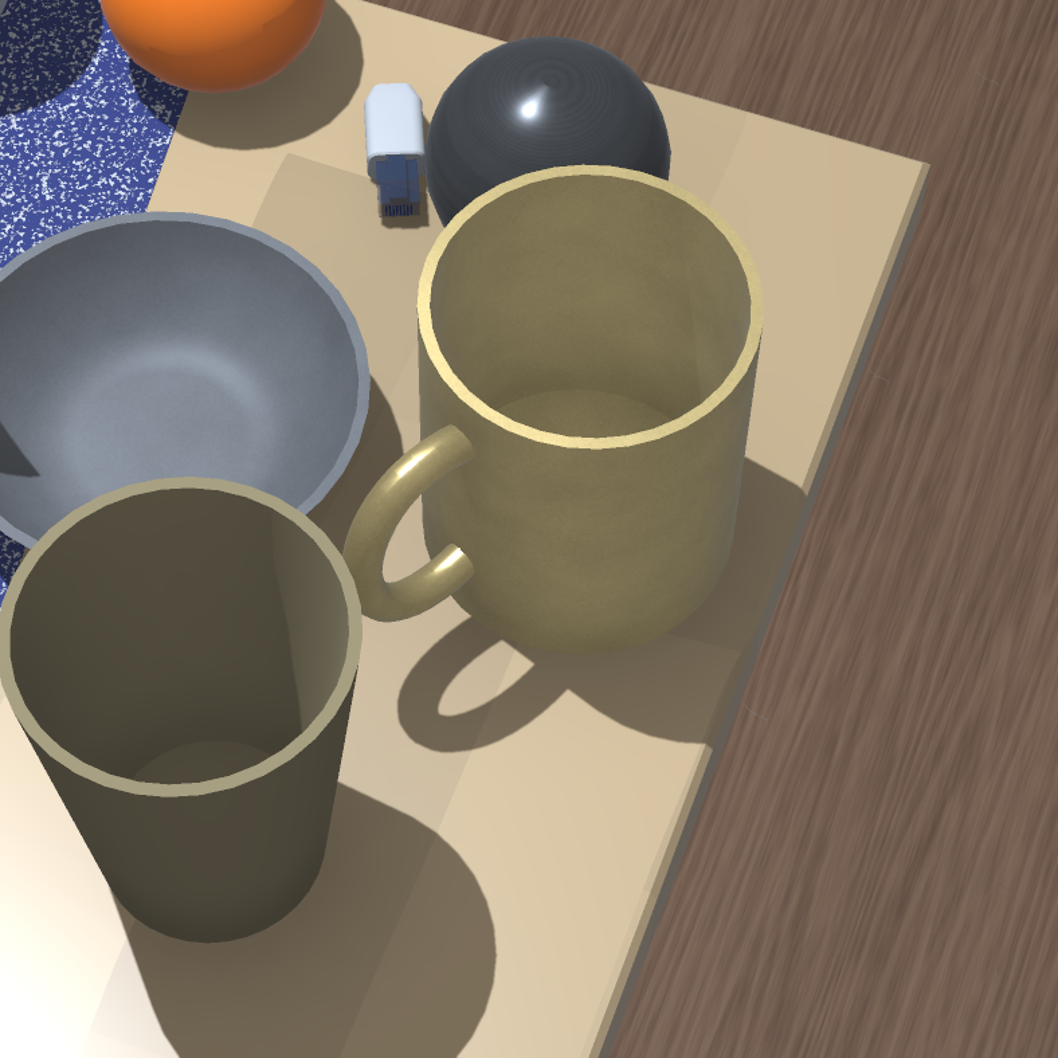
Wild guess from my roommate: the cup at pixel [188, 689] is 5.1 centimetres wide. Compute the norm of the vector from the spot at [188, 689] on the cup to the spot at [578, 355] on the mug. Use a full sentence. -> The segment joining the spot at [188, 689] on the cup and the spot at [578, 355] on the mug has a length of 14.3 centimetres.
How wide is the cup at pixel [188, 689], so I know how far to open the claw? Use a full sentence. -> Measured across, the cup at pixel [188, 689] comes to 7.7 centimetres.
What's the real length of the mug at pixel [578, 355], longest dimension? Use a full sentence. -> The overall length of the mug at pixel [578, 355] works out to 12.6 centimetres.
